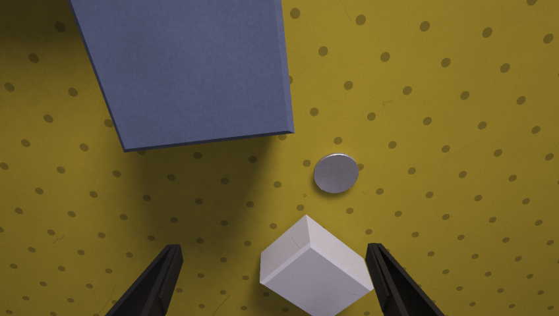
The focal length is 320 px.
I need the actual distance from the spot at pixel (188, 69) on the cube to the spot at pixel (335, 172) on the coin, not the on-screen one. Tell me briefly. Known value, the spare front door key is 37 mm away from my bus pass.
About 78 mm, straight-line.
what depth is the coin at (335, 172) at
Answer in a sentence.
I'd estimate 130 mm.
